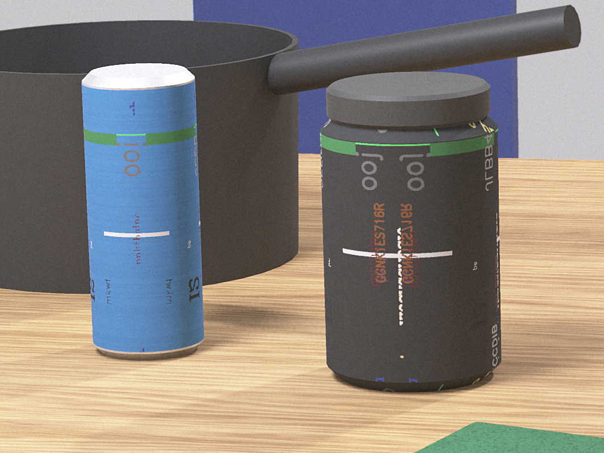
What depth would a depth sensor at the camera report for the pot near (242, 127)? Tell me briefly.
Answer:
158 centimetres from the camera.
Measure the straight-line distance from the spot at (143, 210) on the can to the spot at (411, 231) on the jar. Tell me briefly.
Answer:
About 14 centimetres, straight-line.
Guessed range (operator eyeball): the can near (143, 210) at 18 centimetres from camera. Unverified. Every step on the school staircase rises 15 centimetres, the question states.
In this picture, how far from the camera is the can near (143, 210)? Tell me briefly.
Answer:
It's about 141 centimetres away.
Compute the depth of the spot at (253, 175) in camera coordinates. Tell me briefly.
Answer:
Somewhere near 159 centimetres.
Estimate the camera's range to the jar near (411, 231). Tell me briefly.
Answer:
I'd say 133 centimetres.
